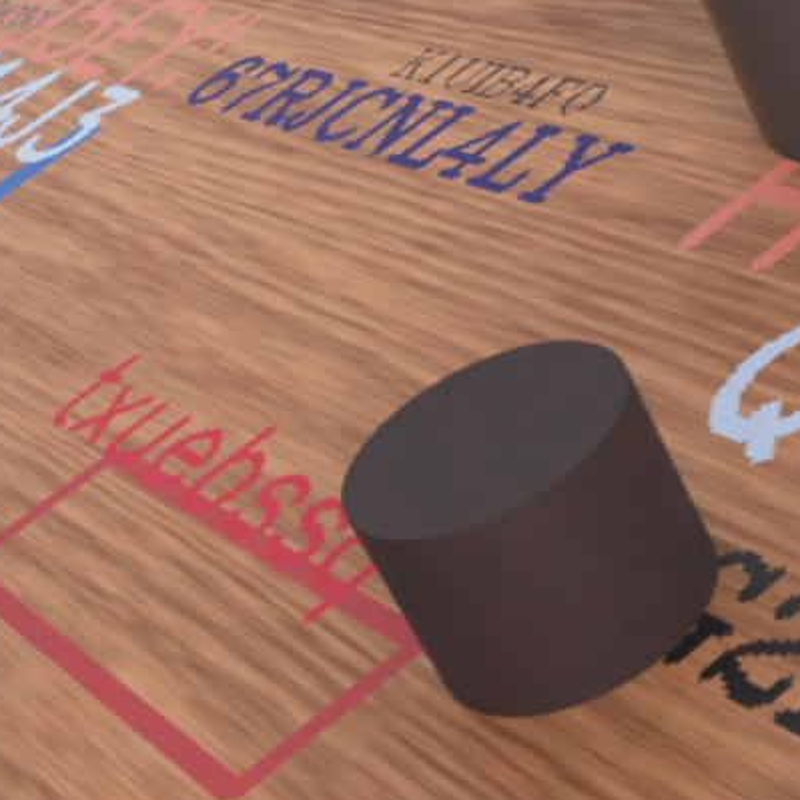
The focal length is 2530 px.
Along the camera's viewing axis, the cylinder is 272 mm out.
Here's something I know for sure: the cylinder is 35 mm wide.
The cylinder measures 35 mm across.
